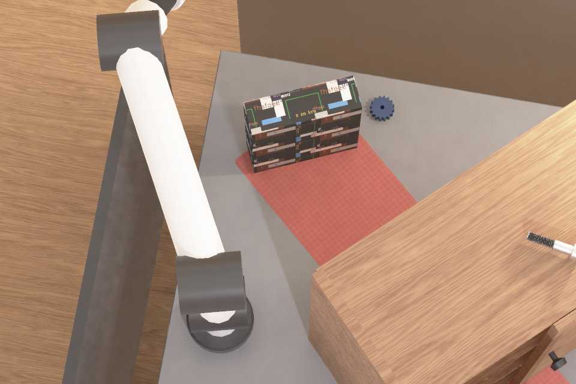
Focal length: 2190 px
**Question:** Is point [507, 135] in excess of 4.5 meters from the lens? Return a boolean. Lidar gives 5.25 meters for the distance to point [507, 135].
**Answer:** True

